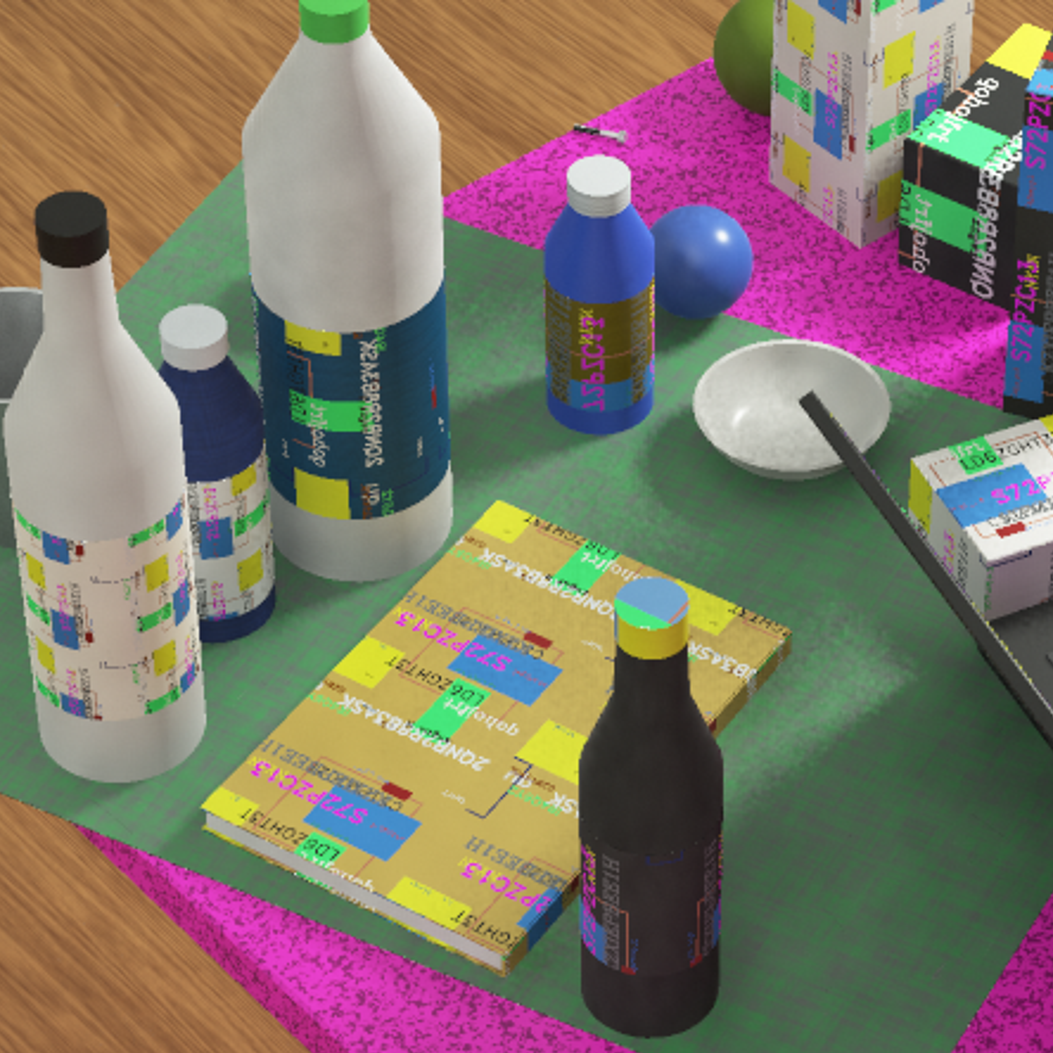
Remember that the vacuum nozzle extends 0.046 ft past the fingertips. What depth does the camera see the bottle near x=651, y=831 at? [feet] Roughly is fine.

6

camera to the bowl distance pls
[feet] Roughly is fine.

8

